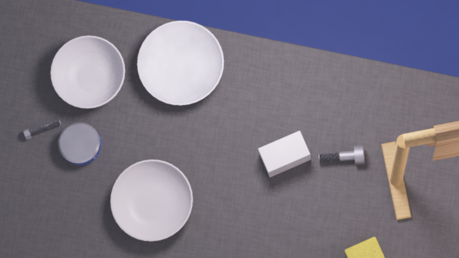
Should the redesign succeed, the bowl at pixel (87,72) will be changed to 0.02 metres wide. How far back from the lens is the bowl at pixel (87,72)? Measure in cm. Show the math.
Real span: about 15.0 cm
Endpoints: (52, 63), (123, 80)
Apparent span = sqrt((123 - 52)^2 + (80 - 63)^2) = 73 px
Focal length: about 1710 px
Depth = focal length * real span / apparent span = 1710 * 15.0 / 73 = 351.4 cm
